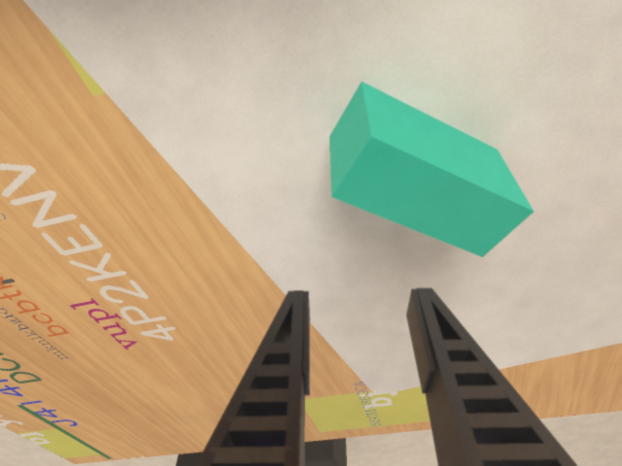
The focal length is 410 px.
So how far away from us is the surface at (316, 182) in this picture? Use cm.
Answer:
17.2 centimetres
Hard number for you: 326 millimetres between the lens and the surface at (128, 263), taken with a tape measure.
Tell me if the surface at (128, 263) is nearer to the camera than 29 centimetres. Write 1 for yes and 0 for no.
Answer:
0
